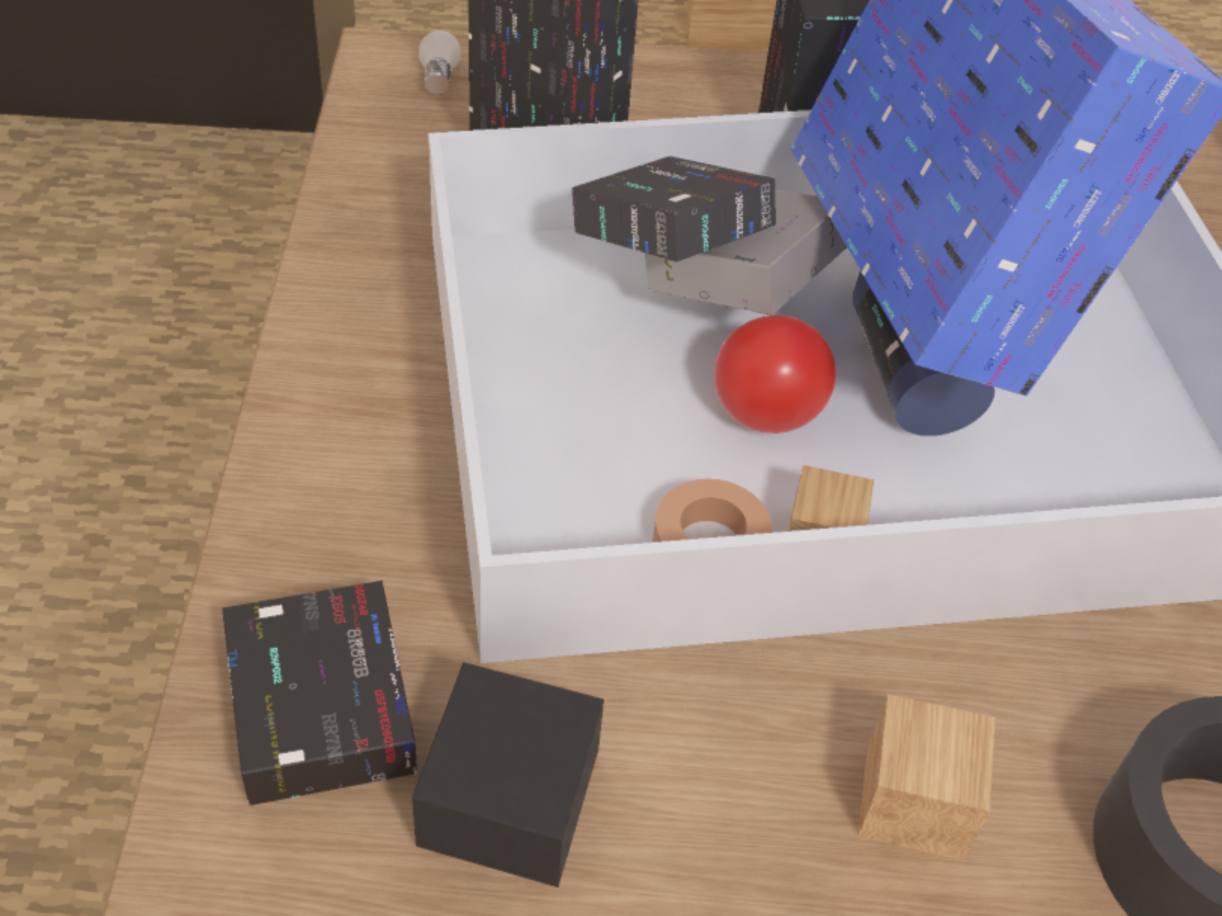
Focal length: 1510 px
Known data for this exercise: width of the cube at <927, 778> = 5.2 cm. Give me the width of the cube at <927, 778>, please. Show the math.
Real size = 5.2 cm (your figure)
So the width is 5.2 cm.
